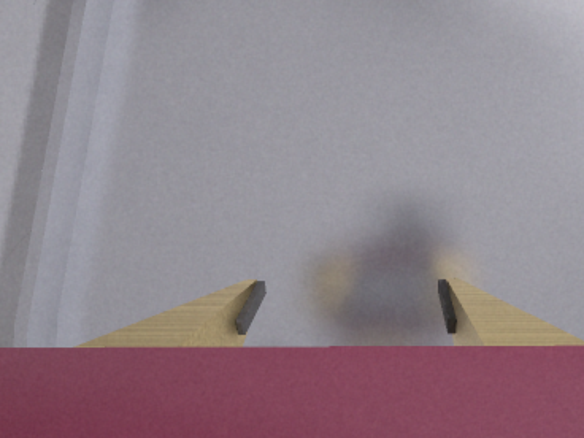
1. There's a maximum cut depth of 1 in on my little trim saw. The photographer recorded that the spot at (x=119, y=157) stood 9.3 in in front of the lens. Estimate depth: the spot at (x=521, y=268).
~6.9 in.
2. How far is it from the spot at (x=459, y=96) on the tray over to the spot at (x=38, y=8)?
~9.4 in.
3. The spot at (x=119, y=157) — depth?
9.3 in.
